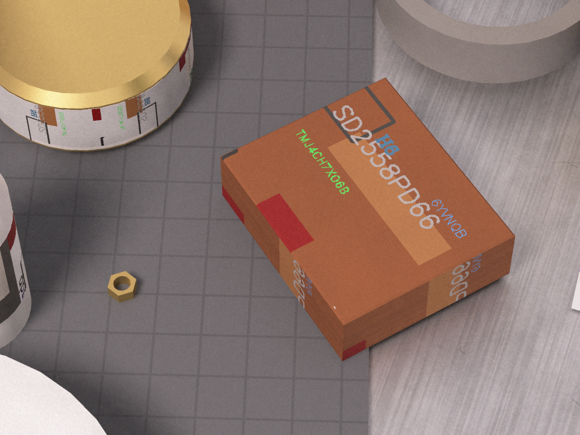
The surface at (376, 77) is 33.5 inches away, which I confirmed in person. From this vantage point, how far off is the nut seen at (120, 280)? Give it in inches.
30.8
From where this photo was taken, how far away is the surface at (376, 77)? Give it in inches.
33.5
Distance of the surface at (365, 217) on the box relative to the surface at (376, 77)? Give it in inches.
4.1
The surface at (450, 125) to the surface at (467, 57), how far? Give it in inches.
1.2
